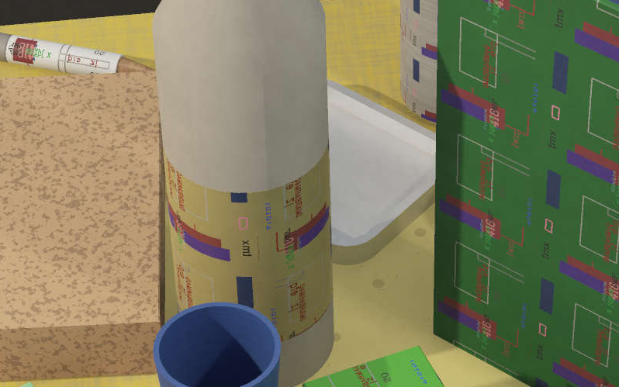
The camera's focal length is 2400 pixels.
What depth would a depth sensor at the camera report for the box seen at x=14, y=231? About 1380 millimetres.
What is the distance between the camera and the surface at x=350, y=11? It's 1591 millimetres away.
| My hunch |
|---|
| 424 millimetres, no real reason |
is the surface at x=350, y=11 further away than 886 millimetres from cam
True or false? true
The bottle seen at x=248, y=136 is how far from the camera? Roughly 1209 millimetres from the viewpoint.
